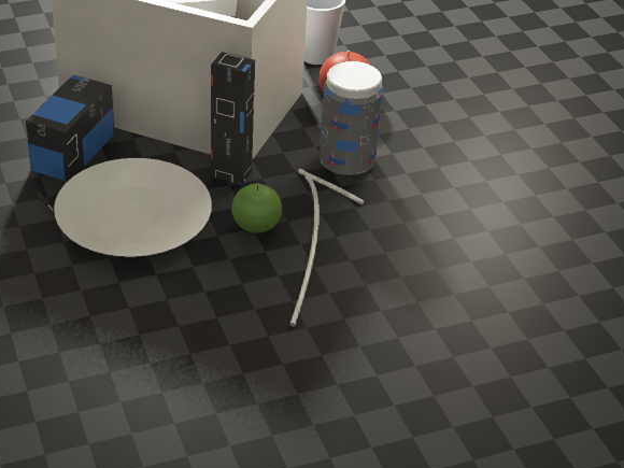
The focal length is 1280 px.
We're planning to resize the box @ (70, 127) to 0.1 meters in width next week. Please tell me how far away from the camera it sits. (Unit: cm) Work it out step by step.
Physical size ≈ 10.3 cm
Endpoints: (45, 101), (96, 152)
Apparent size = √((96 - 45)² + (152 - 101)²) = 72 px
Distance = focal length × physical size / apparent size = 1280 × 10.3 / 72 = 183.1 cm
